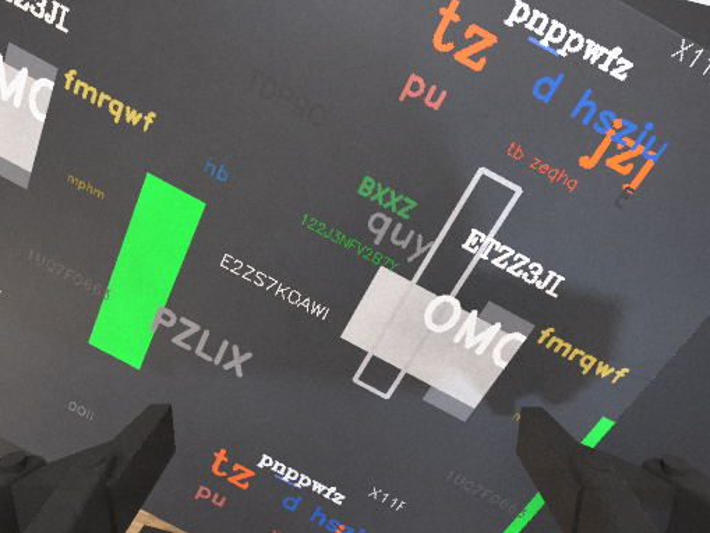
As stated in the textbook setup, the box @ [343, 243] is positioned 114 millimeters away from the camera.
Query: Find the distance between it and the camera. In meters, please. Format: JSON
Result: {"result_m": 0.114}
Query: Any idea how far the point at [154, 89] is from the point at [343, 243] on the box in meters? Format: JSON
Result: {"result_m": 0.061}
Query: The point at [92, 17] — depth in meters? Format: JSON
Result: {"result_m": 0.106}
